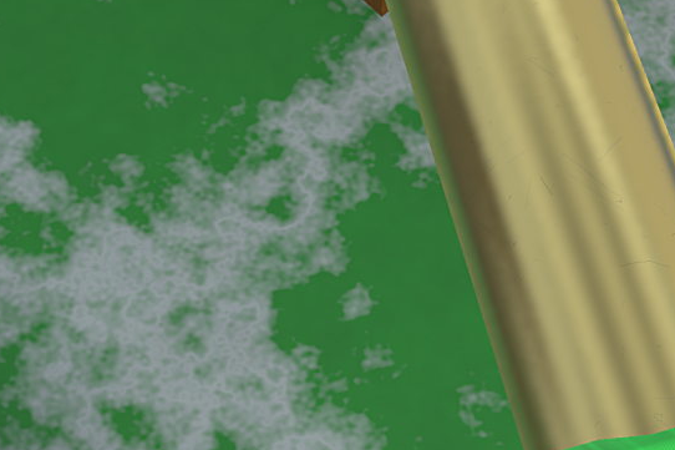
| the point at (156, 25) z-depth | 2.33 m |
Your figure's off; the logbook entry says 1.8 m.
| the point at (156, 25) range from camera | 1.8 m |
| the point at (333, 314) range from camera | 1.69 m |
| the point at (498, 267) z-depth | 0.47 m |
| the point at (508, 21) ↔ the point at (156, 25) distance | 1.31 m |
